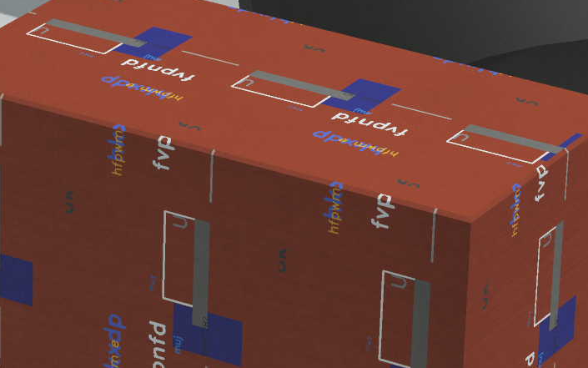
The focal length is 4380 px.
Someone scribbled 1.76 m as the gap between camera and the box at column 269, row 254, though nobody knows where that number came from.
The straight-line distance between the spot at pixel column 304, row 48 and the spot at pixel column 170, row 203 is 0.06 m.
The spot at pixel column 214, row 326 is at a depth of 0.88 m.
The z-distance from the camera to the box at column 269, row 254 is 0.87 m.
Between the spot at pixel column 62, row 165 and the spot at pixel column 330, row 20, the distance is 0.19 m.
